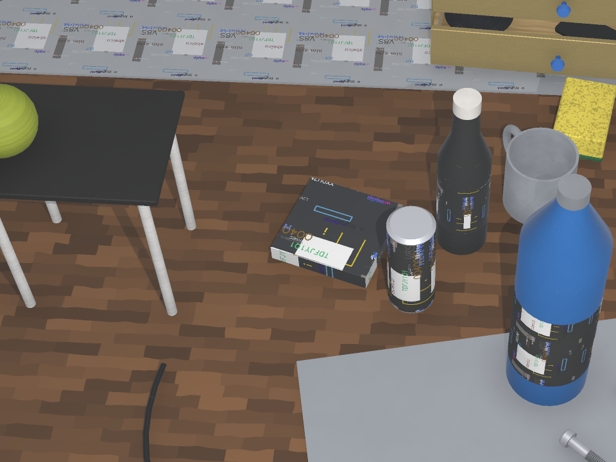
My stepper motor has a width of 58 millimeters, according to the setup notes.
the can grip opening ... 52 millimeters
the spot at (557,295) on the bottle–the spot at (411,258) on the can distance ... 207 millimeters
